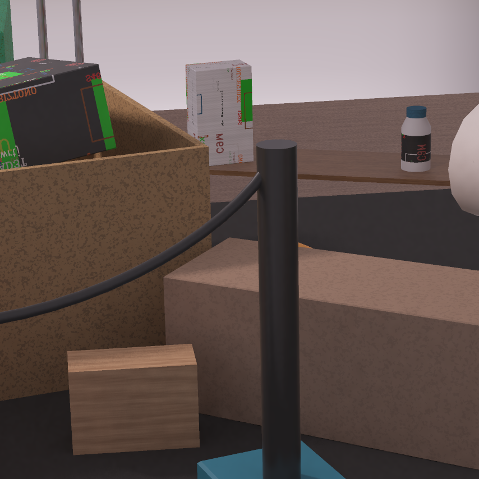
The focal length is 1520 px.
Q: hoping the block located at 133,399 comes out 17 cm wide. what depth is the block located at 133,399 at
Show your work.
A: Actual size ~ 8.4 cm
Edge pixels: (70, 403), (197, 395)
Size in the image = sqrt((197 - 70)**2 + (403 - 395)**2) = 127 px
Depth = focal length * actual size / size in the image = 1520 * 8.4 / 127 = 100.5 cm
